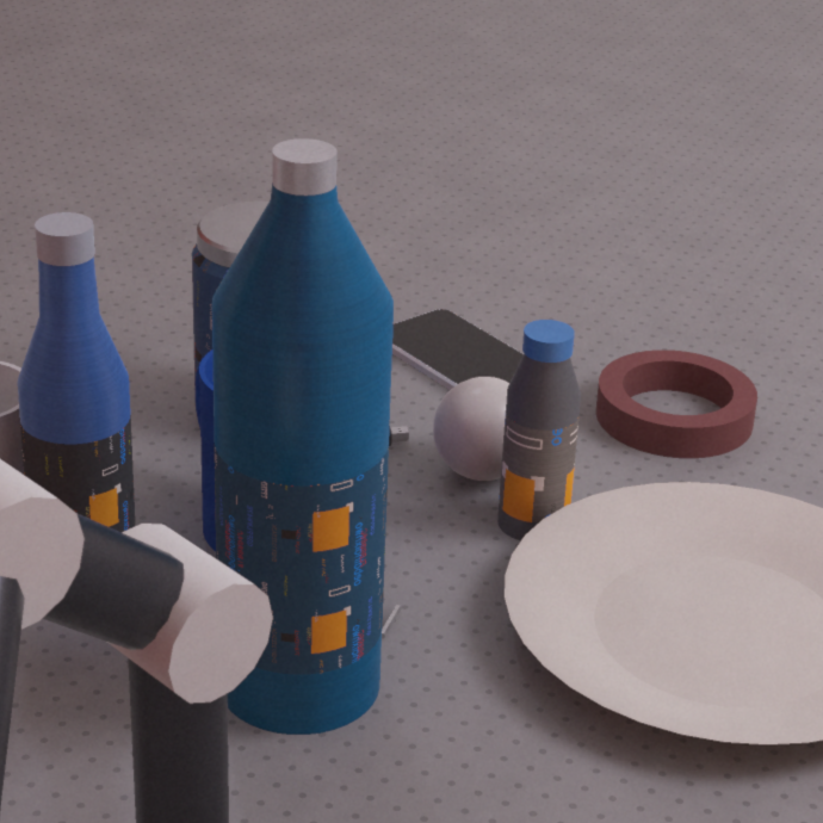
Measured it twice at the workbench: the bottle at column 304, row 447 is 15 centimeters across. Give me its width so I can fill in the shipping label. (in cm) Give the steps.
Actual span ≈ 15.0 cm (given)
There's nothing to calculate: the width is 15.0 cm.
